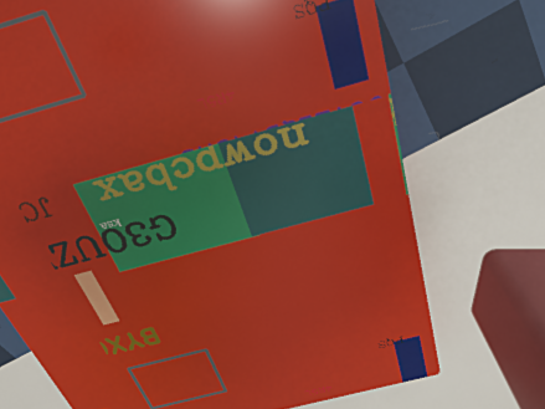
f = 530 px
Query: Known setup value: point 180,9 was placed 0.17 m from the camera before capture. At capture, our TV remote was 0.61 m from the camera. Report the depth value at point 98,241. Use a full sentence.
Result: The z-distance from the camera to point 98,241 is 0.21 m.
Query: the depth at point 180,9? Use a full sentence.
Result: In camera coordinates, point 180,9 has a depth of 0.17 m.
